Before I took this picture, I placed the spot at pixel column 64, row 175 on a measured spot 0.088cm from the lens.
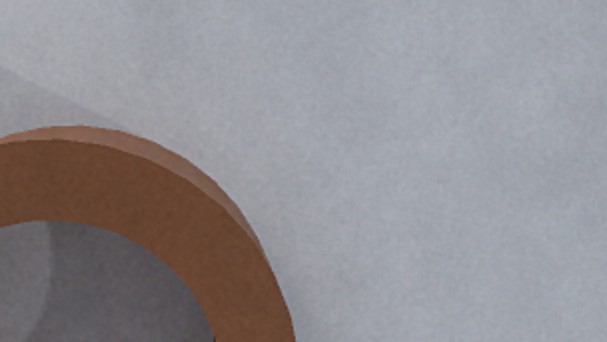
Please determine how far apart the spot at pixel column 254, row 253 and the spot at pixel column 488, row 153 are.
8.4cm
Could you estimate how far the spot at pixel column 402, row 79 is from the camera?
26.4cm
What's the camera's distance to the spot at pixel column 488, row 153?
26.9cm
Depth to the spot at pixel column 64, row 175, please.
It looks closer to 20.8cm, so I'd double-check that 0.088cm.
